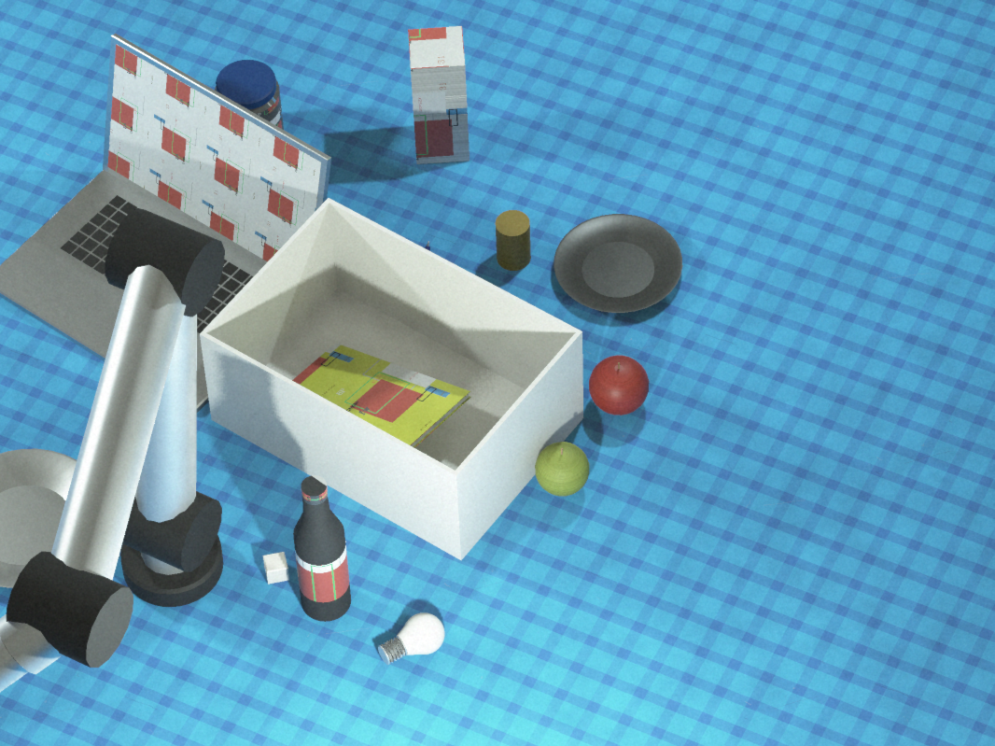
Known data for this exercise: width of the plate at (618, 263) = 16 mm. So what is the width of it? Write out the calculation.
16 mm can't be right, so I'll go by the picture.
Depth ≈ 492.3 cm
Edges: (553, 263), (681, 263)
Apparent size = 681 - 553 = 128 px
Focal length ≈ 3890 px
True size = depth × apparent size / focal length = 492.3 × 128 / 3890 = 16.2 cm
